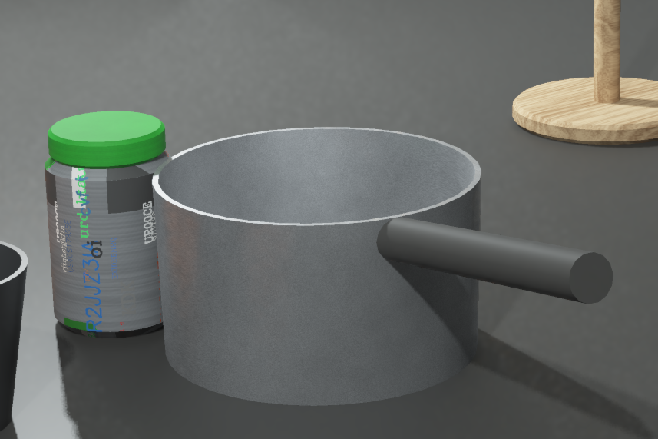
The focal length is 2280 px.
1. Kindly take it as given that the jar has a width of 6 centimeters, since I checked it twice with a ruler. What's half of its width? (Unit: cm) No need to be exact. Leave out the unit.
3
